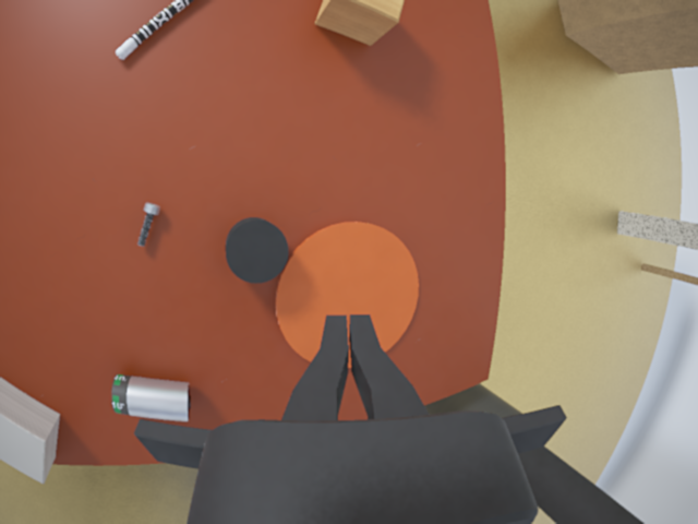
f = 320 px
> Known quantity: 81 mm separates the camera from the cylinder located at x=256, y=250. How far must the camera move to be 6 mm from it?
75 mm
